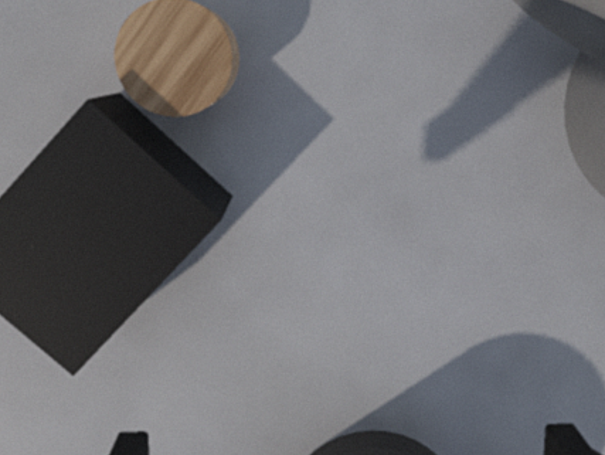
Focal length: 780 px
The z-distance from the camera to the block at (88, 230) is 7.6 in.
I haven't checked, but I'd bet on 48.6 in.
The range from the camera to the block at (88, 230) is 7.6 in.
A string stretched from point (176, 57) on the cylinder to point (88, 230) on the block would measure 1.9 in.
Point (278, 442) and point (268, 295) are 1.9 in apart.
